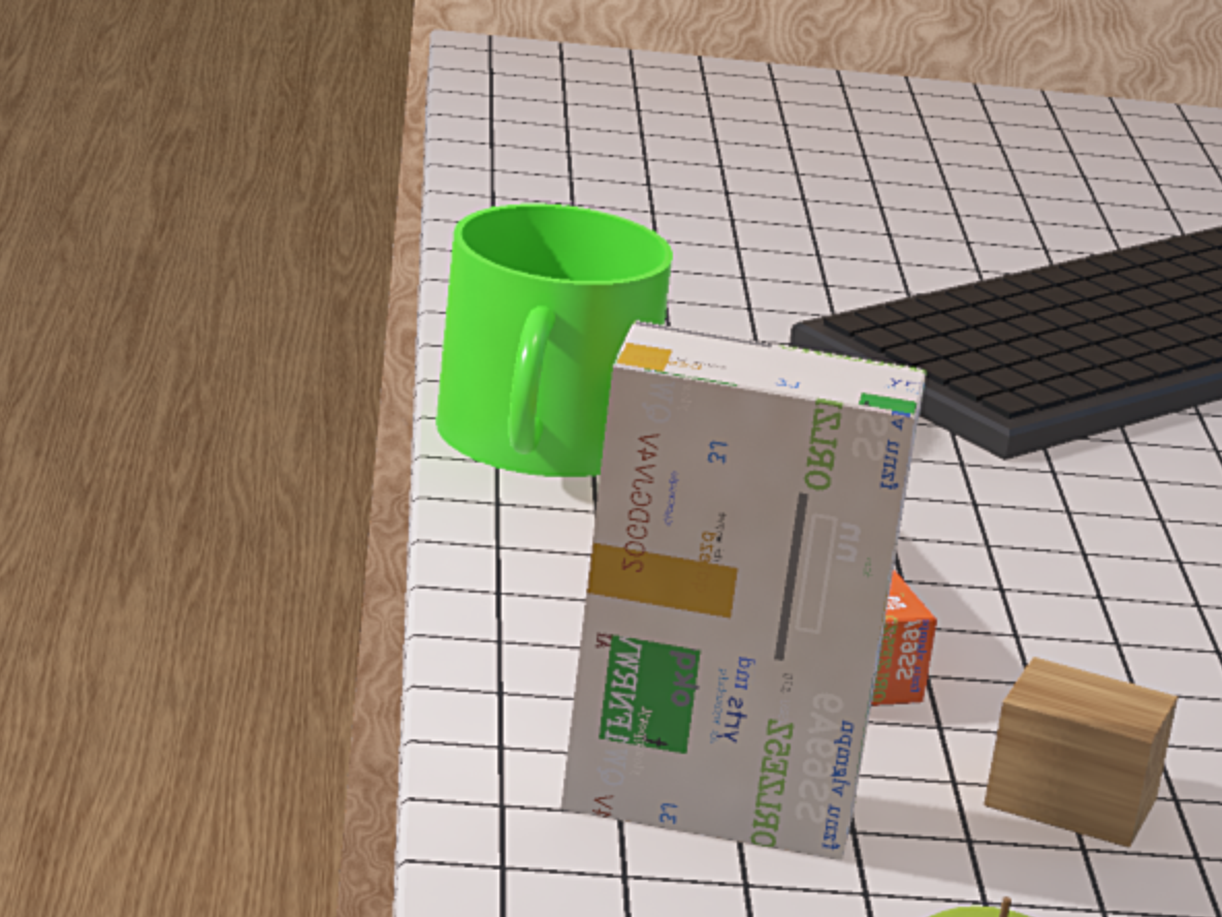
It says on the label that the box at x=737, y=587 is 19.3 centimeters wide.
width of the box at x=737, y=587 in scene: 19.3 centimeters
